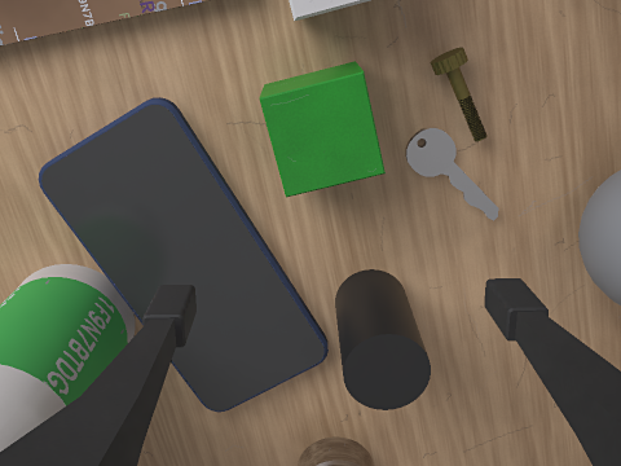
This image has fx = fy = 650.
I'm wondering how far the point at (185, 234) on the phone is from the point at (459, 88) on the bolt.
134 millimeters.
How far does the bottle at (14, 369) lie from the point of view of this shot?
224 millimeters.
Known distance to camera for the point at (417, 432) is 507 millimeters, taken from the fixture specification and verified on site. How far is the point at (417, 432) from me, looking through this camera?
507 millimeters.
